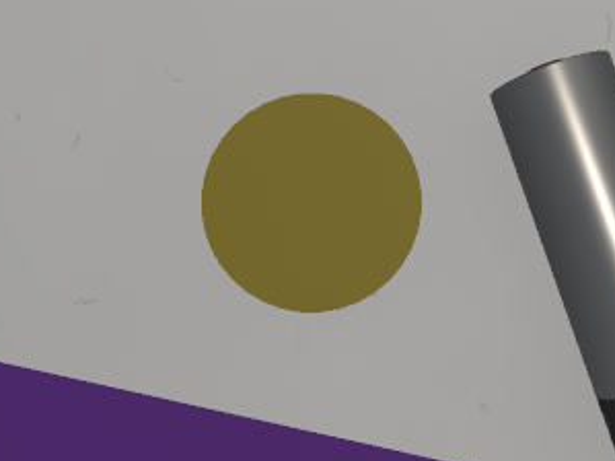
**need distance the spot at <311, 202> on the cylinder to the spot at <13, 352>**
Approximately 2.9 inches

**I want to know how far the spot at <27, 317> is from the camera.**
Approximately 7 inches

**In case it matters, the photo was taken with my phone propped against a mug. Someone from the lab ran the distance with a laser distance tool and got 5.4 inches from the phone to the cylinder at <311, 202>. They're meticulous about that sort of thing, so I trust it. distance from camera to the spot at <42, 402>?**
Approximately 7 inches

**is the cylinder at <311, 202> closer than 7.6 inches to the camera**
Yes

